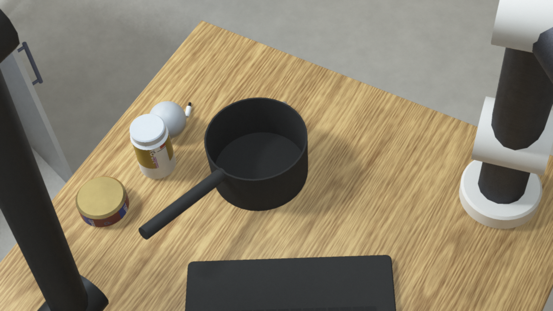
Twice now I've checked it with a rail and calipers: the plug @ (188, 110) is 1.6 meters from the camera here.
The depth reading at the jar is 1.45 meters.
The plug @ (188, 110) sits 1.6 meters from the camera.
